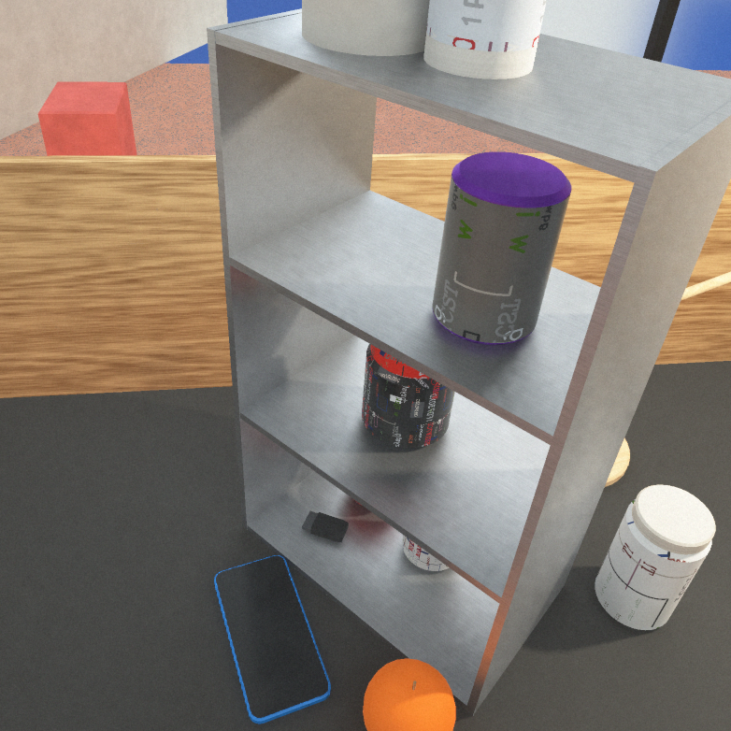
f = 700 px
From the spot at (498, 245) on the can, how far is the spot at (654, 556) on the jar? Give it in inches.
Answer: approximately 14.3 inches
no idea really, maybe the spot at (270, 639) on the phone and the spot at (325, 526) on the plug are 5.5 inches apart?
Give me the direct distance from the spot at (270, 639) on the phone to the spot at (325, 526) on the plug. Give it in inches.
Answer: approximately 5.2 inches
